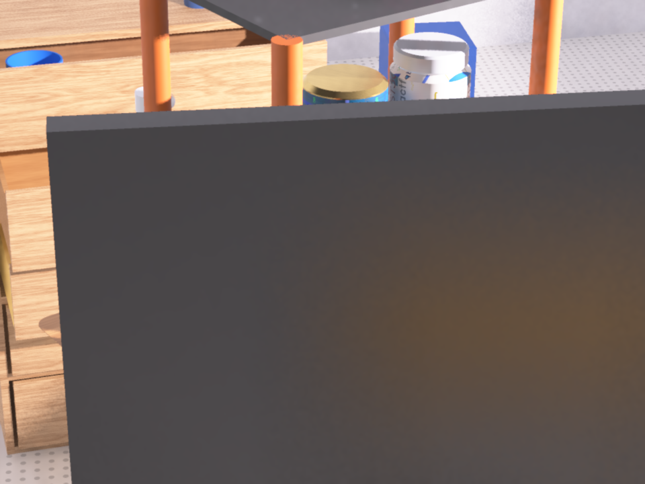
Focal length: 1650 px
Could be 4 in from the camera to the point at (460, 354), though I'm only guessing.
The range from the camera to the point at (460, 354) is 35 in.
